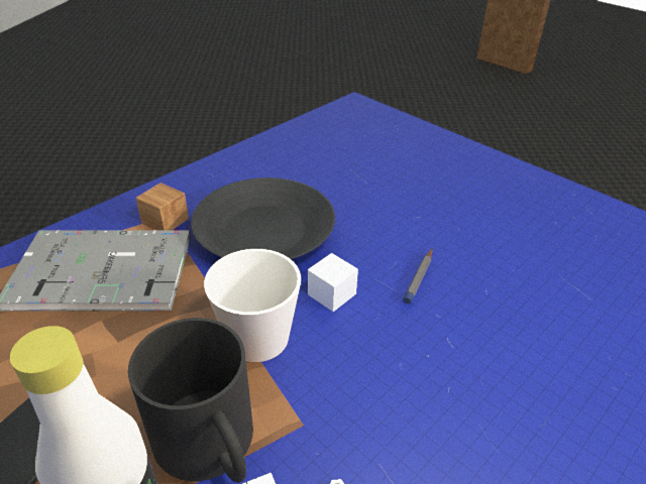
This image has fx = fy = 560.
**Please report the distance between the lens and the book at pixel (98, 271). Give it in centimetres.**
64 centimeters

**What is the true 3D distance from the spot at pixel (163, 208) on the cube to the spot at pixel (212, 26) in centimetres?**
329 centimeters

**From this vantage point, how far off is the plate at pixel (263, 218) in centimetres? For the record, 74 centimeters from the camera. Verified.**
74 centimeters

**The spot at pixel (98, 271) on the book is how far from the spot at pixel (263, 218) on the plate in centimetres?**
22 centimeters

